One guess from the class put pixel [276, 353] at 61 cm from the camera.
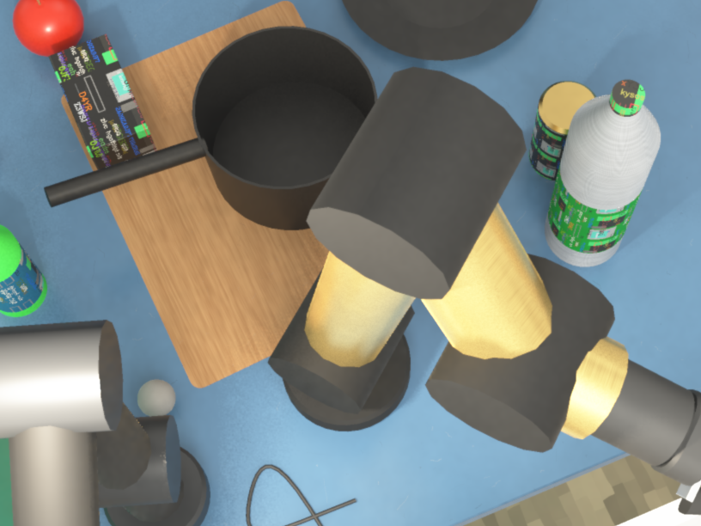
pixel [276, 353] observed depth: 121 cm
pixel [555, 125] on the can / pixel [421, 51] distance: 24 cm
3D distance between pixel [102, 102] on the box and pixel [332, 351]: 44 cm
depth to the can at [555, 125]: 131 cm
